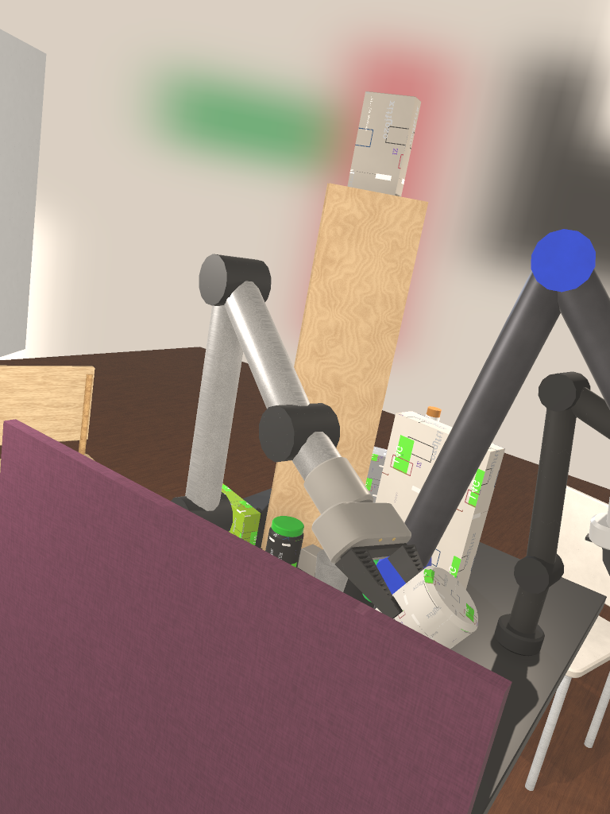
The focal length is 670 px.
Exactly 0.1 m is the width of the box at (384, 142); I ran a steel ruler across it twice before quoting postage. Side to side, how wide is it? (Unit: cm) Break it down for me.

Actual size ≈ 10.0 cm (from the question)
So the width is 10.0 cm.
